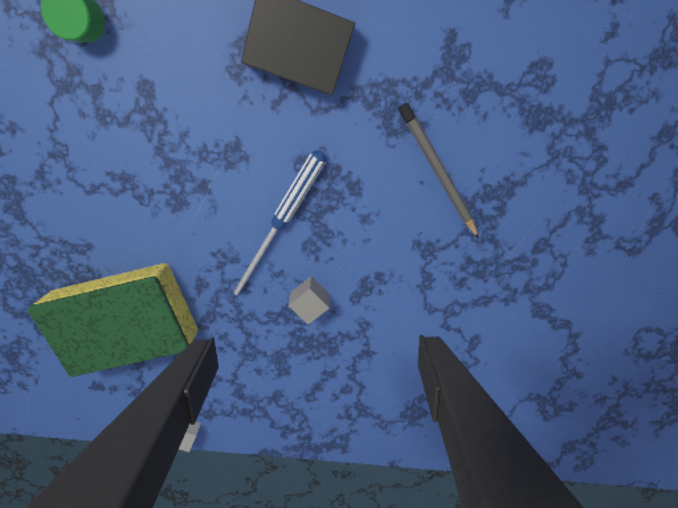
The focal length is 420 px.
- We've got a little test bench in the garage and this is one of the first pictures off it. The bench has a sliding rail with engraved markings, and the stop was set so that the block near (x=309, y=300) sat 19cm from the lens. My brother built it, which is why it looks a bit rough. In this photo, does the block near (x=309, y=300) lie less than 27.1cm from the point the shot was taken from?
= Yep
